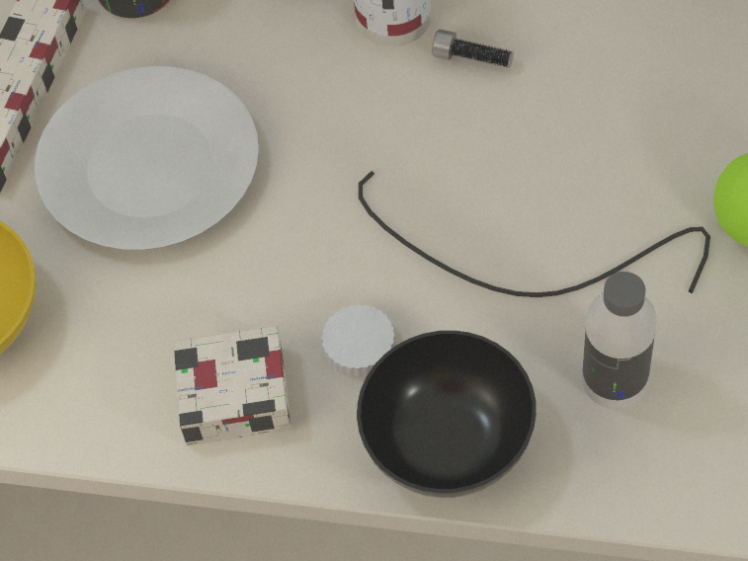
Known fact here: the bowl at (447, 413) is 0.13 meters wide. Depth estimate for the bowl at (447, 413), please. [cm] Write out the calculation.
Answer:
Physical span = 13.0 cm (given)
Edge pixels: (368, 374), (524, 452)
Span in the image = sqrt((524 - 368)^2 + (452 - 374)^2) = 174 px
Focal length: about 1830 px
Depth = focal length * physical span / span in the image = 1830 * 13.0 / 174 = 136.7 cm
